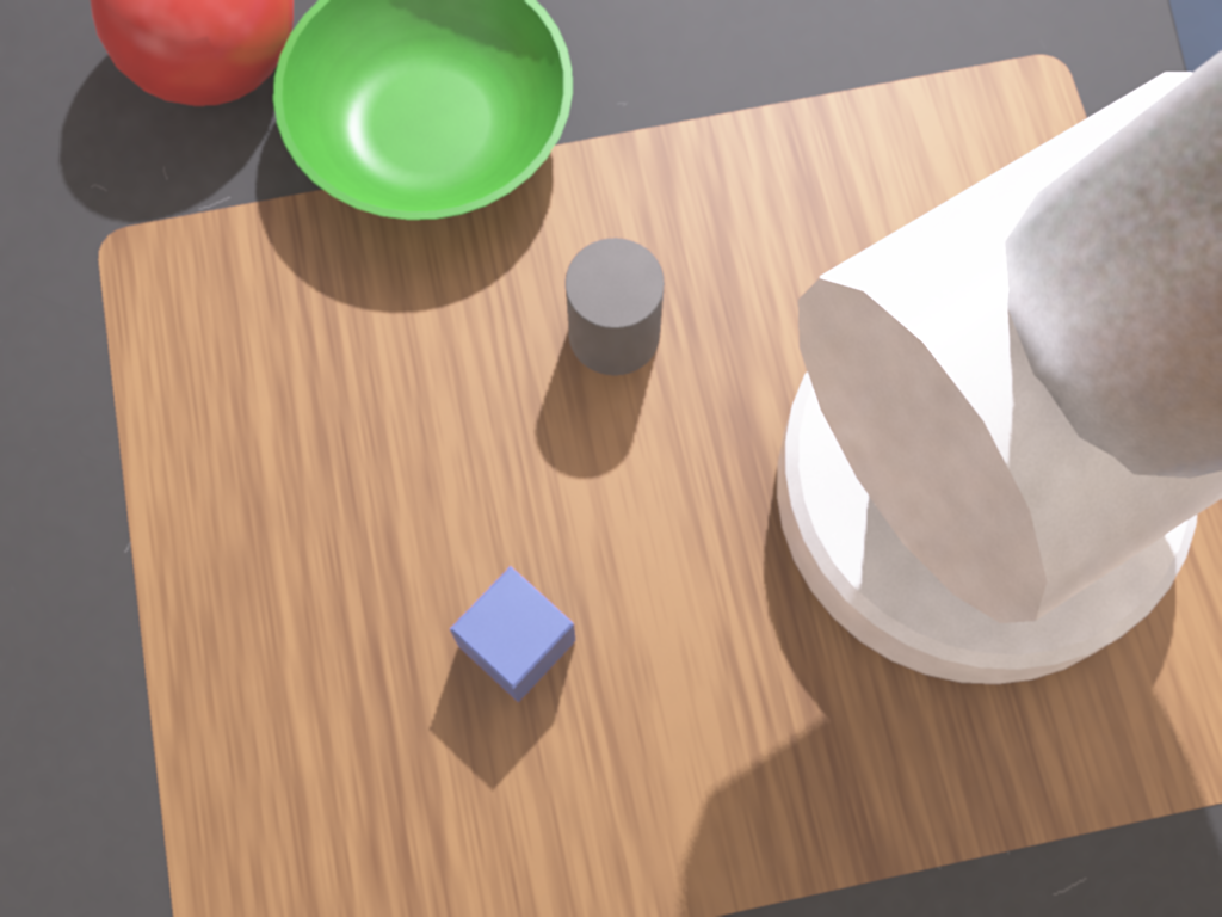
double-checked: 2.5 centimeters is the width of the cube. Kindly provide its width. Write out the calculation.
Real size: about 2.5 cm, as given
Answer: 2.5 cm
